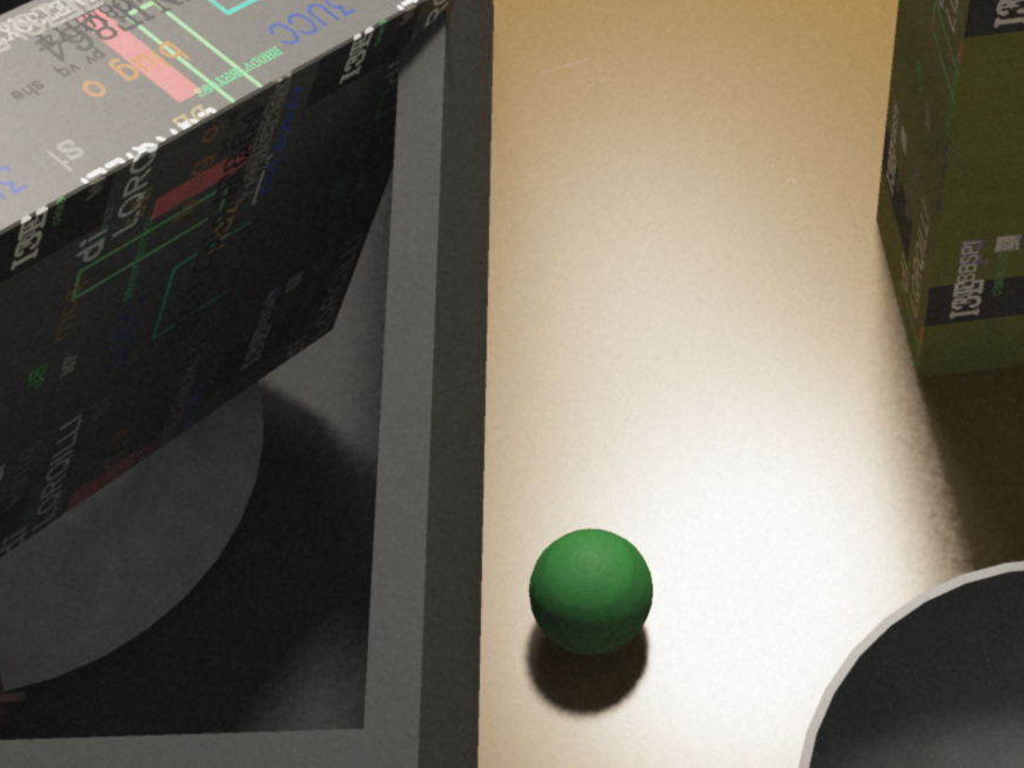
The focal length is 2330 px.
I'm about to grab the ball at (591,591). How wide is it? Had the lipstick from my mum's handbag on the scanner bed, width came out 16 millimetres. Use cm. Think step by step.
Depth ≈ 73.2 cm
Edges: (529, 591), (652, 591)
Size in pixels = 652 - 529 = 123 px
True size = depth * size in pixels / focal length = 73.2 * 123 / 2330 = 3.9 cm
